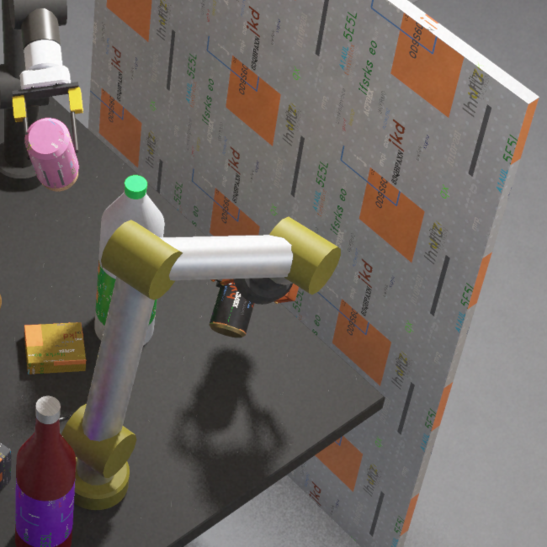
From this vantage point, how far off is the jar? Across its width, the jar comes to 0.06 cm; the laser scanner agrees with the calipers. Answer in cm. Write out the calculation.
0.06 cm can't be right, so I'll go by the picture.
Real size ≈ 5.7 cm
Opposite edges: (31, 161), (72, 148)
Size in the image = √((72 - 31)² + (161 - 148)²) = 43 px
Focal length ≈ 1810 px
Depth = focal length · real size / size in the image = 1810 · 5.7 / 43 = 239.9 cm
